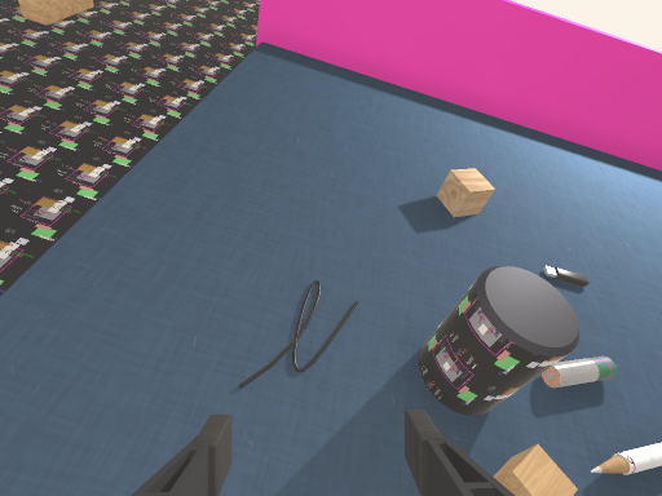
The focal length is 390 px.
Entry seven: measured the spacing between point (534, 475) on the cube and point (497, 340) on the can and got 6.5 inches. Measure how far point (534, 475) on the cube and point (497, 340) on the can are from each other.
The stated value is 6.5 inches.
